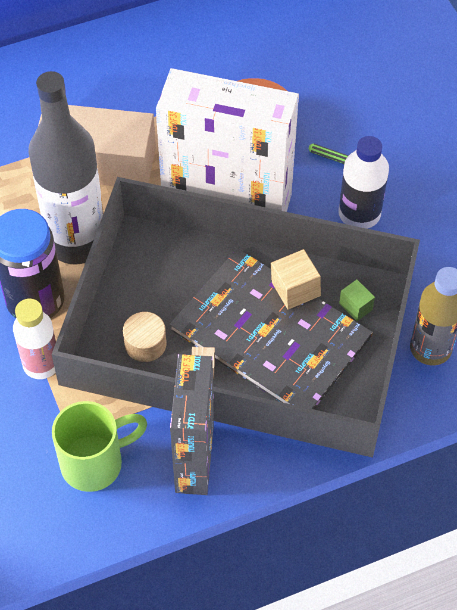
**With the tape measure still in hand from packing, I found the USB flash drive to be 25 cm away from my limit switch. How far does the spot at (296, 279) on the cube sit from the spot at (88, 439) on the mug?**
31 cm

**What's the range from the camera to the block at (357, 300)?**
159 cm

